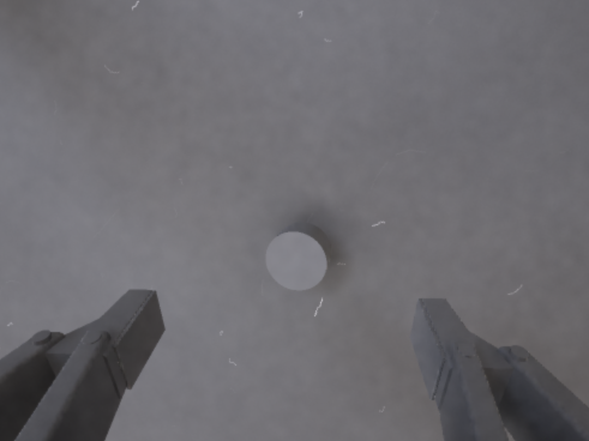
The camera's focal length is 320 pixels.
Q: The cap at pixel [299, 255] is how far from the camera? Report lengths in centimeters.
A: 17.9
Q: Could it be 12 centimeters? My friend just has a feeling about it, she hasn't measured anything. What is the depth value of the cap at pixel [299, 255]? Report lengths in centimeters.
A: 17.9
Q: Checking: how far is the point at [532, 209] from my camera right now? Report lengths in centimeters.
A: 15.9
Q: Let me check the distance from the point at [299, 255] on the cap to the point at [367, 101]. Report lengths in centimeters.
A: 9.1
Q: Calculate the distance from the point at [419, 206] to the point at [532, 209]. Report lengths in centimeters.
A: 5.6
